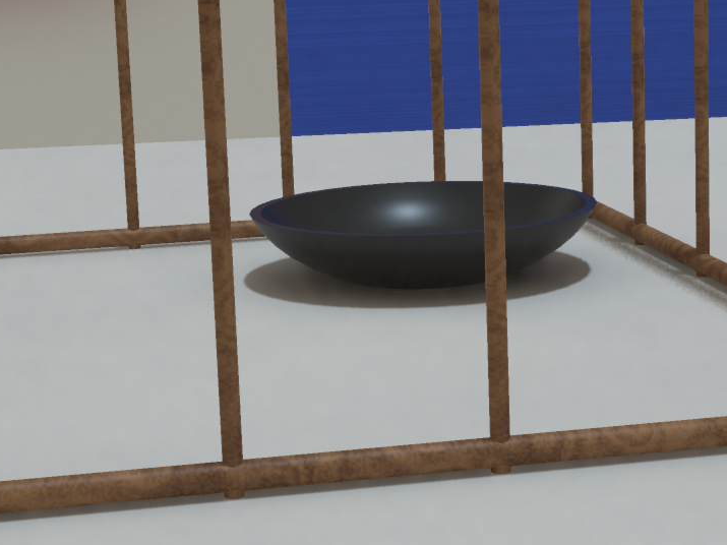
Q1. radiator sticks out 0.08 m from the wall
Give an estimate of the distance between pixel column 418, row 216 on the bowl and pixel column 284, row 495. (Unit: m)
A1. 0.24 m.

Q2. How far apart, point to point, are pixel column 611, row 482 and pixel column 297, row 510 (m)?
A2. 0.06 m.

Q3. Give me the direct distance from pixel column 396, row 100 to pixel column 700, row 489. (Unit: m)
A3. 1.13 m.

